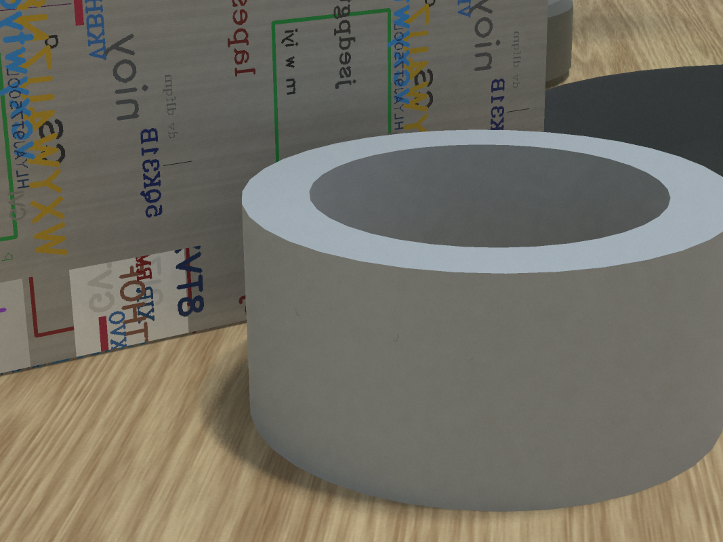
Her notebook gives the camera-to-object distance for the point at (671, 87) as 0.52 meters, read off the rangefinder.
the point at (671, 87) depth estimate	0.52 meters.
